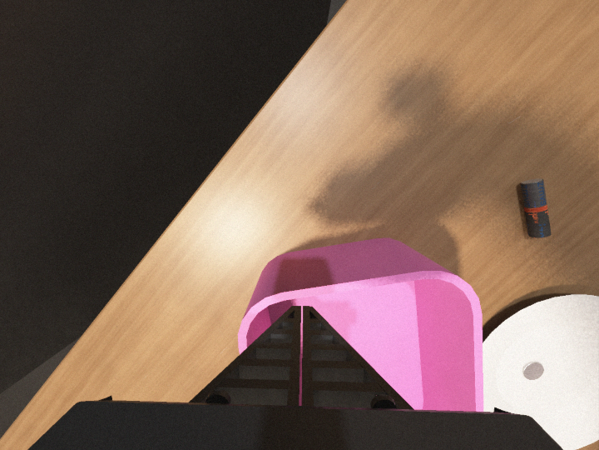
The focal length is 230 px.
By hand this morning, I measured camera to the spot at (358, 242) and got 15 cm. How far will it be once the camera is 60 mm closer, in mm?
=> 90 mm.
